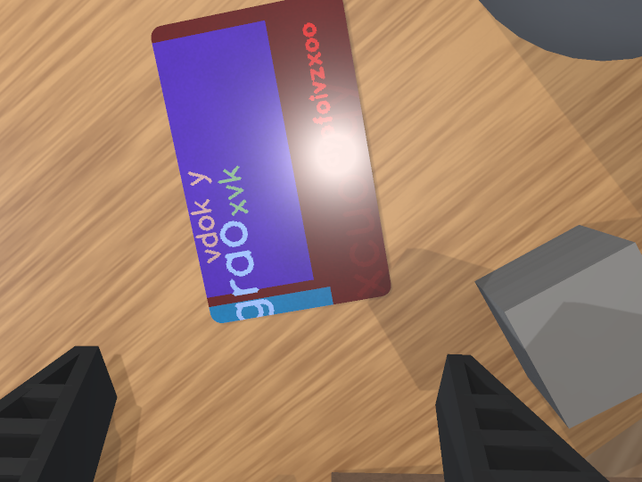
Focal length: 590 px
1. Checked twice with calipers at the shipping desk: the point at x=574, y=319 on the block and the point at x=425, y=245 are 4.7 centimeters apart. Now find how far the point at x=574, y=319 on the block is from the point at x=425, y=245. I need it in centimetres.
4.7
